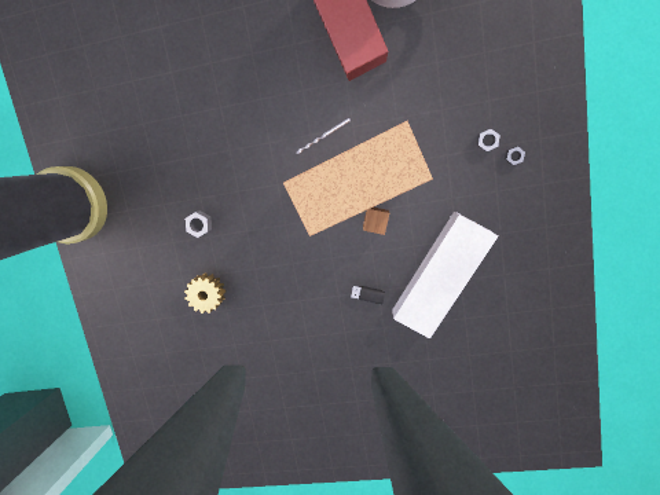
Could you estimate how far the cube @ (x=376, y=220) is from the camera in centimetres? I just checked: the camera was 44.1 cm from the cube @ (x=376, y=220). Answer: 44.1 centimeters.
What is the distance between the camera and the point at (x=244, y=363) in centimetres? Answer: Approx. 51.9 centimeters.
